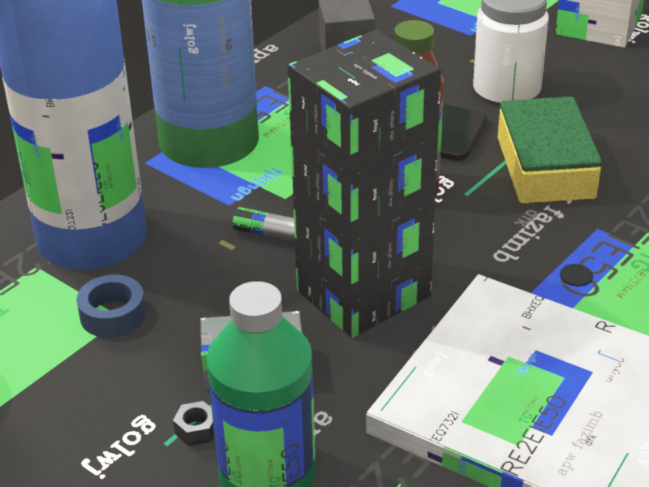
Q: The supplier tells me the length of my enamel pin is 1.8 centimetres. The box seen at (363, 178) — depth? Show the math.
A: Real size ~ 21.2 cm
Endpoints: (362, 34), (374, 326)
Size in pixels = sqrt((374 - 362)**2 + (326 - 34)**2) = 292 px
Focal length ~ 1290 px
Distance = focal length * real size / size in pixels = 1290 * 21.2 / 292 = 93.7 cm
